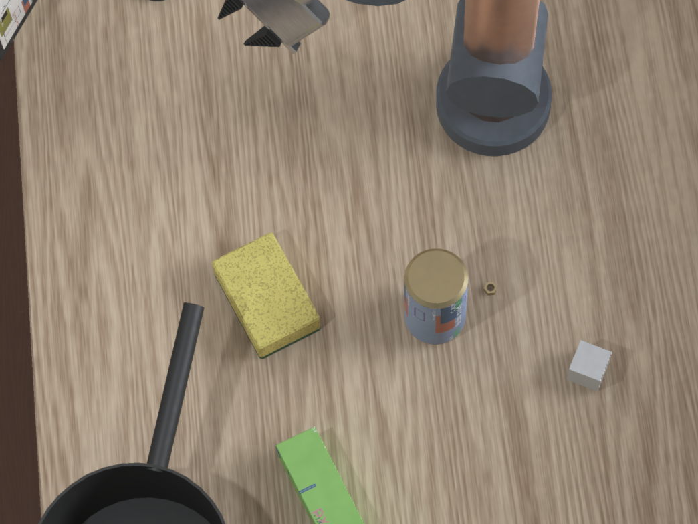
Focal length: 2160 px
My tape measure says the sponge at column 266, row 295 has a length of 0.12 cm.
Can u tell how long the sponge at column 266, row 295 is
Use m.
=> Roughly 0.12 m. The 0.12 cm figure must have the wrong number or unit.
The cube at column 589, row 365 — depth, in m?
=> 2.27 m
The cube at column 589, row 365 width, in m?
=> 0.04 m
